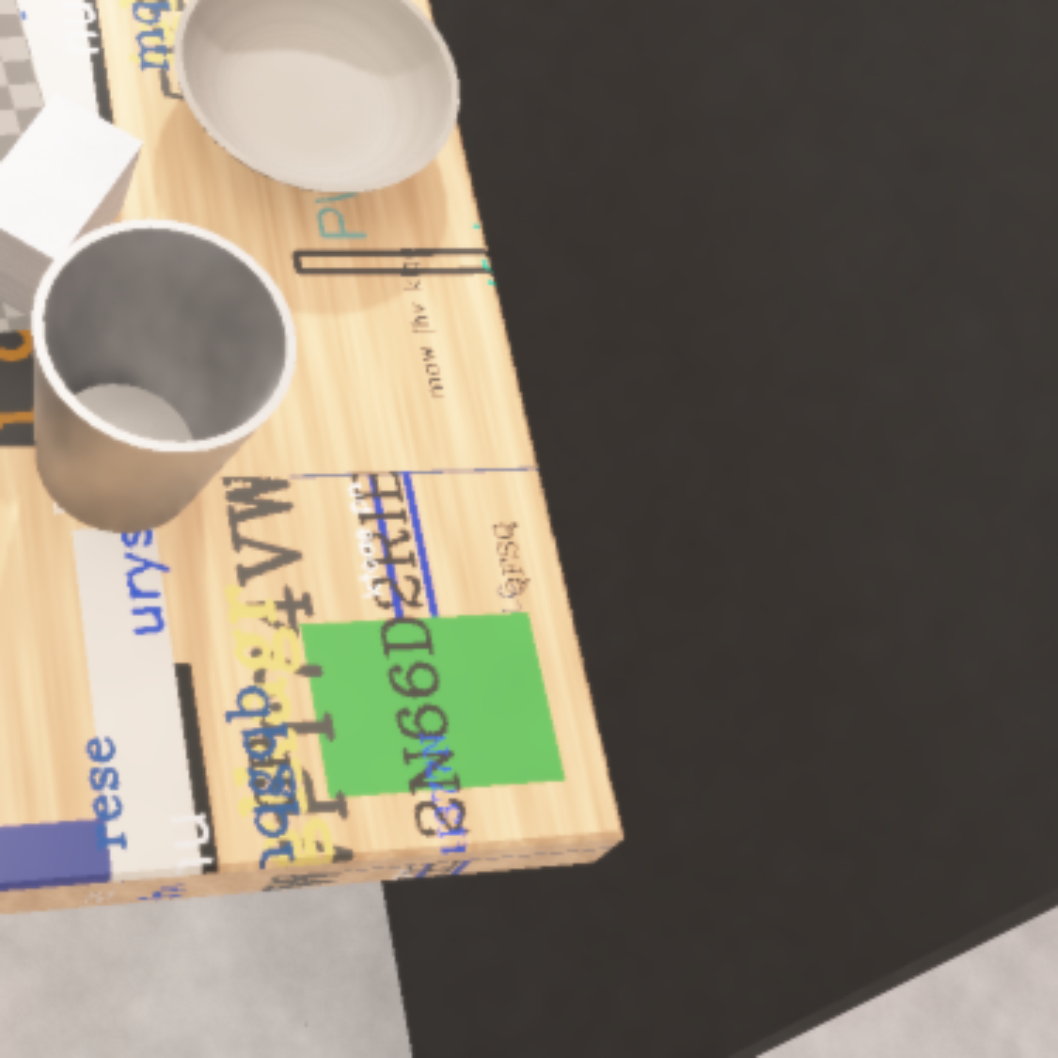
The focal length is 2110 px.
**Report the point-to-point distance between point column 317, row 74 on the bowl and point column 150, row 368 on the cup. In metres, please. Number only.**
0.151

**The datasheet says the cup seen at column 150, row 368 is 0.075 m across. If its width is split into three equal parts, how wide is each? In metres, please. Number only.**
0.025

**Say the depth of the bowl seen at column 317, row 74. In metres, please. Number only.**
0.763

